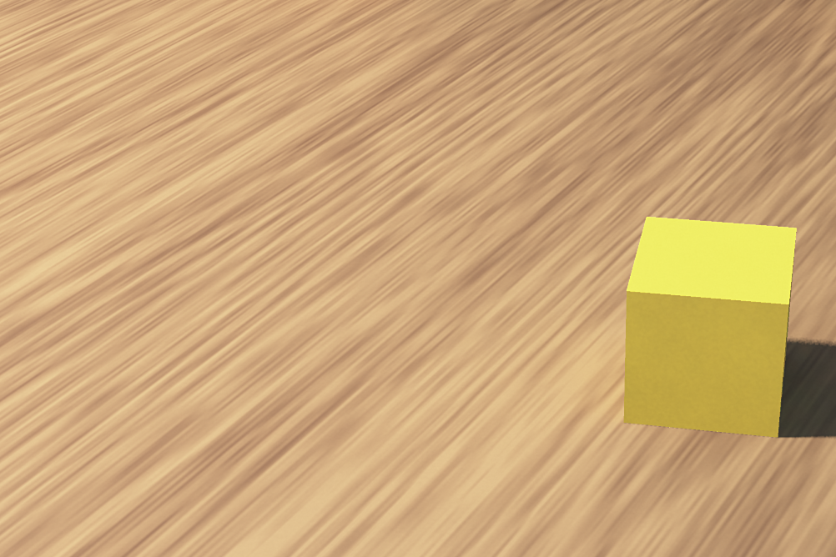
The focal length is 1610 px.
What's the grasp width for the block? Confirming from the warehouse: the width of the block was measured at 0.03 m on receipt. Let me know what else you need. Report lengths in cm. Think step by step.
True span = 3.0 cm (from the question)
There's nothing to calculate: the width is 3.0 cm.
